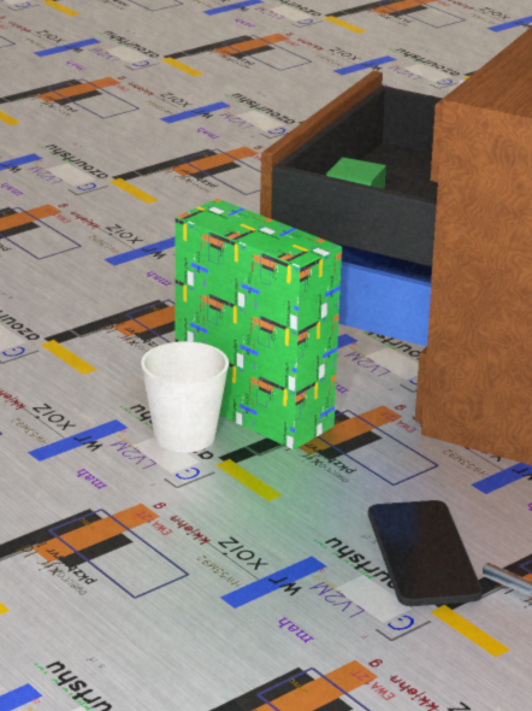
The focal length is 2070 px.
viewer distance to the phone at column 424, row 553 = 1.9m
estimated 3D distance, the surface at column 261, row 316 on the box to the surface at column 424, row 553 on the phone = 0.3m
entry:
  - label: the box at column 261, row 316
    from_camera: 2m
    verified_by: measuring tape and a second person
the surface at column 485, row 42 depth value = 3.1m
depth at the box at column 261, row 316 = 2m
